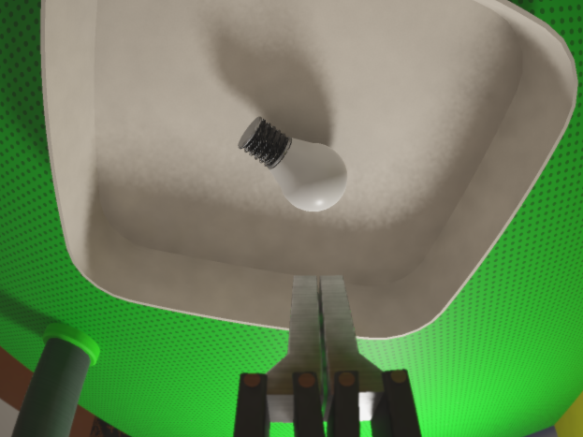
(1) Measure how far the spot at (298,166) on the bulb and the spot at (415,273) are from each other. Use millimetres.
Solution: roughly 186 millimetres
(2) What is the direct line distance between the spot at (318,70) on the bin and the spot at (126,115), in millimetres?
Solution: I'd say 143 millimetres.
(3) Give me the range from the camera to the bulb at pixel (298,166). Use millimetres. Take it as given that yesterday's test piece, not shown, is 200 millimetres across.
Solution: Close to 231 millimetres.
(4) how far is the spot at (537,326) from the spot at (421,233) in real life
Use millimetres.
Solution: Around 304 millimetres, point to point.
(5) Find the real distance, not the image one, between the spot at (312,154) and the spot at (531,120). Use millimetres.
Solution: They're about 158 millimetres apart.
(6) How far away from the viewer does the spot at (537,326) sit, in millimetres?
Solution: Around 436 millimetres.
